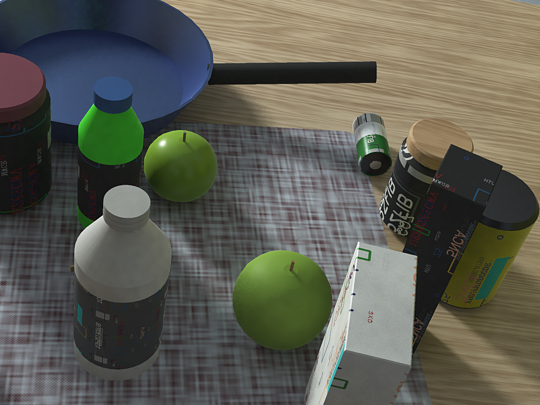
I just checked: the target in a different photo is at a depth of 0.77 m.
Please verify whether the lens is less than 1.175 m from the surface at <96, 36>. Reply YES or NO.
YES
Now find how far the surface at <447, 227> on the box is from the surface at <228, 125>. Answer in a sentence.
The distance from the surface at <447, 227> on the box to the surface at <228, 125> is 0.345 m.
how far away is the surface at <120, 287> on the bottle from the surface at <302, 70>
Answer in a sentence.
As the crow flies, the surface at <120, 287> on the bottle to the surface at <302, 70> is 0.376 m.
